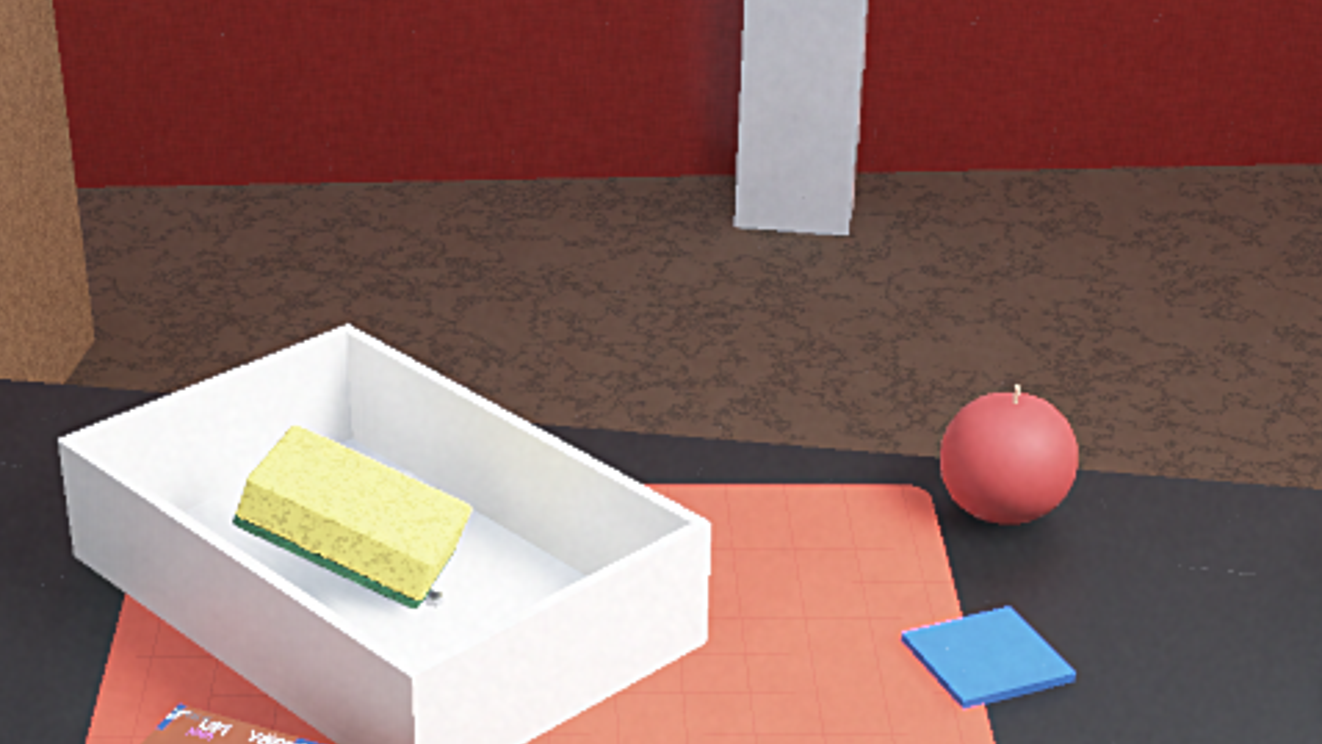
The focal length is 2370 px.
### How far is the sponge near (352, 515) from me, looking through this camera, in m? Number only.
1.26

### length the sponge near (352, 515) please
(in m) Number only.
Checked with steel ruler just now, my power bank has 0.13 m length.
0.11

